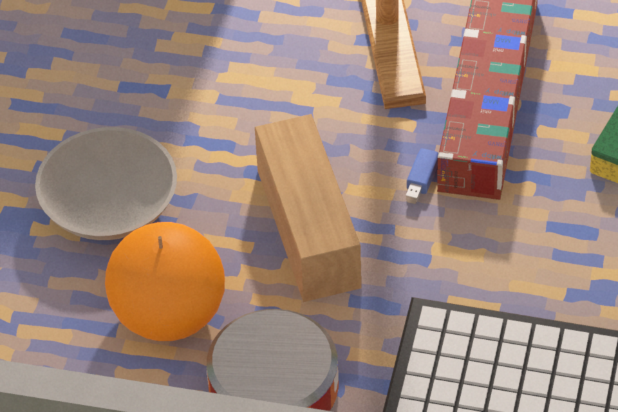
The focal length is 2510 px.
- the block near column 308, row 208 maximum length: 0.13 metres
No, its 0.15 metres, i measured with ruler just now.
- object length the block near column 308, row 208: 0.15 metres
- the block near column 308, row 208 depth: 1.94 metres
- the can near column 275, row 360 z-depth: 1.87 metres
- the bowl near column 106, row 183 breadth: 0.11 metres
